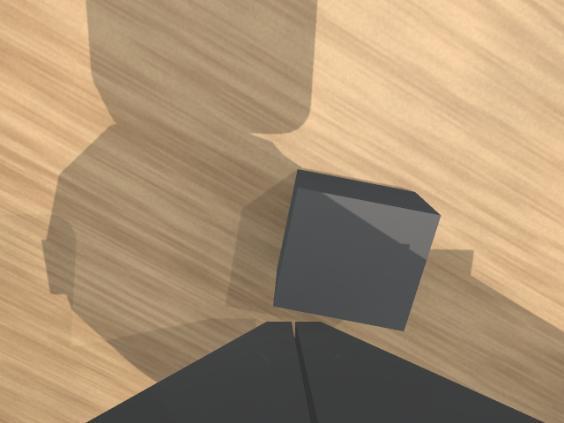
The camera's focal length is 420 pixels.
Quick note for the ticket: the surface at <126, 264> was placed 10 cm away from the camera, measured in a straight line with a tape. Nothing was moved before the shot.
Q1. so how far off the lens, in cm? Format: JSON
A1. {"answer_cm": 10}

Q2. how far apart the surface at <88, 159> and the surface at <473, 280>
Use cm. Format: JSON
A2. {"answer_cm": 9.2}

